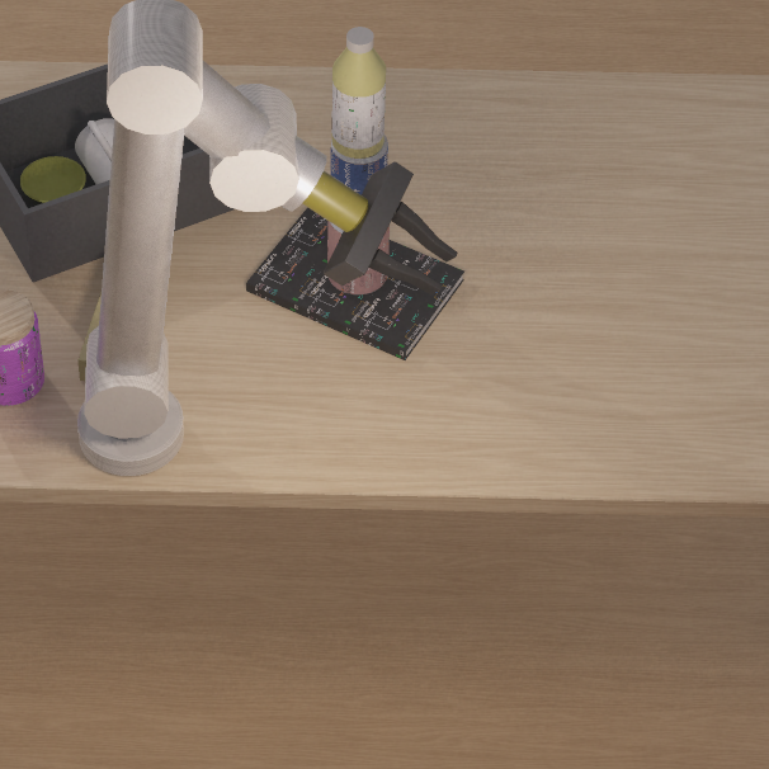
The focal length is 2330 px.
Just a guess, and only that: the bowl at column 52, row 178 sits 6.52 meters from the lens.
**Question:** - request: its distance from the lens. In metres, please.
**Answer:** 2.98

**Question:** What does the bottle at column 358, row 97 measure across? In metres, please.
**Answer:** 0.06

